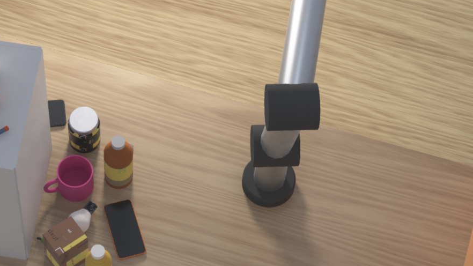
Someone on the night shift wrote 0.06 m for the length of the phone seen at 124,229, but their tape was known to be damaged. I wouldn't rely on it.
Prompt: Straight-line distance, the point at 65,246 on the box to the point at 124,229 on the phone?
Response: About 0.2 m

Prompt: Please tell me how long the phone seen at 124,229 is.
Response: About 0.14 m

